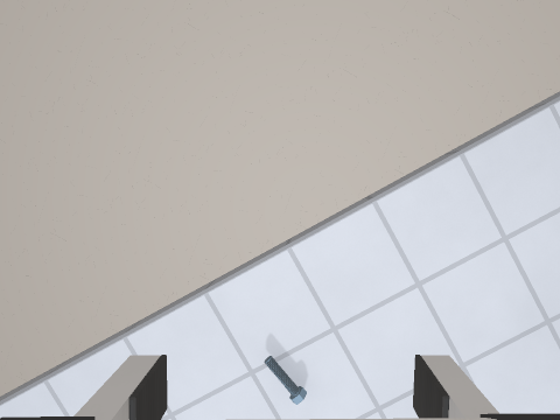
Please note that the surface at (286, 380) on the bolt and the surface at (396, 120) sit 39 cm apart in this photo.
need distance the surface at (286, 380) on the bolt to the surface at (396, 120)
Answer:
39 cm
